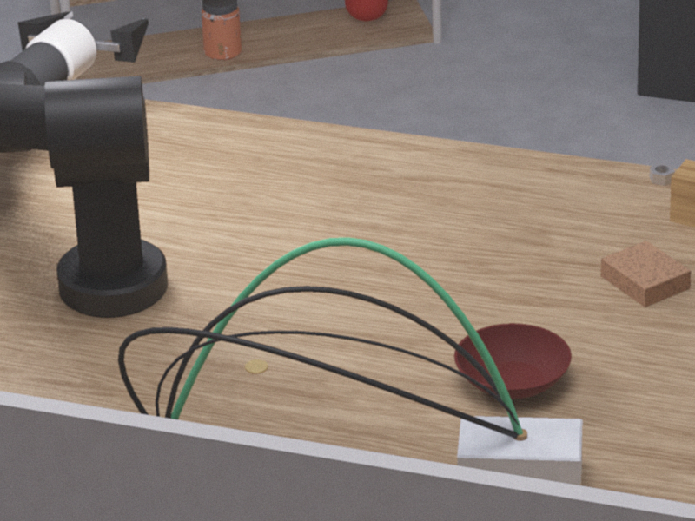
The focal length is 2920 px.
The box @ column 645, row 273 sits 3.1 metres from the camera.
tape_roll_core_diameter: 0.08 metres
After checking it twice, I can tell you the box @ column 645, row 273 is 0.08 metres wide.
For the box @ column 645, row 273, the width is 0.08 metres.
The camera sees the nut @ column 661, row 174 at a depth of 3.24 metres.
